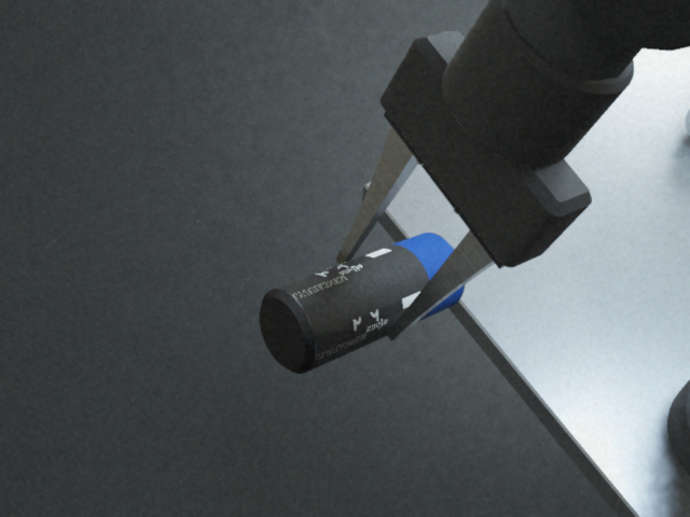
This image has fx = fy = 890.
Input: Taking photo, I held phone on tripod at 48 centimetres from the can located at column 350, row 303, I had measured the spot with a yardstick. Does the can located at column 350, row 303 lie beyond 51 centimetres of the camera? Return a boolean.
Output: false
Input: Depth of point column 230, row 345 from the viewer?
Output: 141 centimetres
